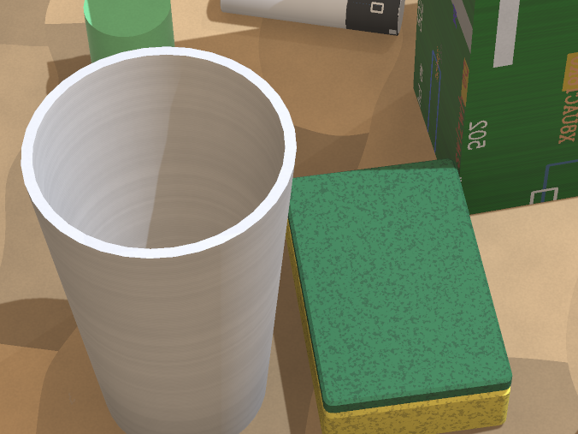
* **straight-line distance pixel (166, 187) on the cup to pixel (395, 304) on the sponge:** 7.9 centimetres
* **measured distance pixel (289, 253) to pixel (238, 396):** 7.2 centimetres
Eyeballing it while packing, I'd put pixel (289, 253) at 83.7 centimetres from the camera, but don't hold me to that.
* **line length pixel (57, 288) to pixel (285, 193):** 14.4 centimetres
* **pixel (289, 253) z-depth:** 58.9 centimetres
